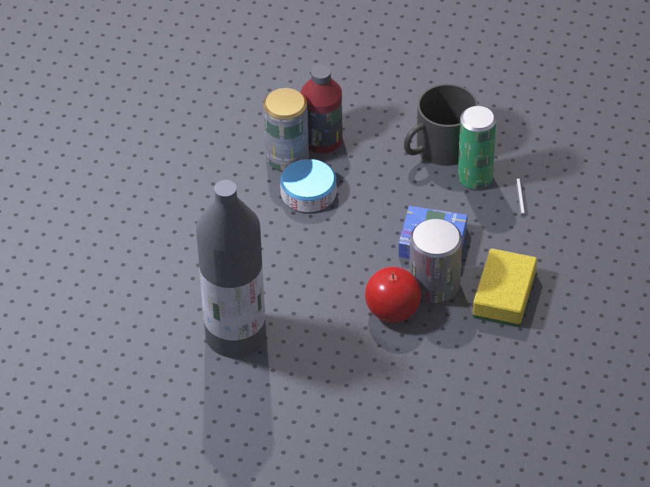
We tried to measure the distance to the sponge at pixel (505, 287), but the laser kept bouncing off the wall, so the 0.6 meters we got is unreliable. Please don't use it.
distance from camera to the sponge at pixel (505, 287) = 3.3 meters
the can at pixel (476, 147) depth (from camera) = 3.4 meters
